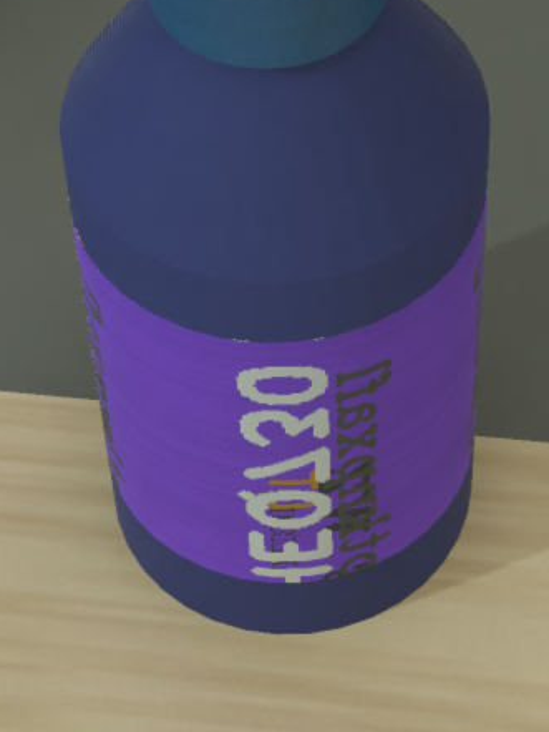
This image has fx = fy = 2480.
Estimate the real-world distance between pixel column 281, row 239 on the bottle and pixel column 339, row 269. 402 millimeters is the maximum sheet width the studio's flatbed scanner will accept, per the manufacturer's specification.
Roughly 8 millimeters

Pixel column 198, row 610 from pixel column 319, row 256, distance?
Roughly 90 millimeters

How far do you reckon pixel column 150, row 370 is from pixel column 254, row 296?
Roughly 28 millimeters

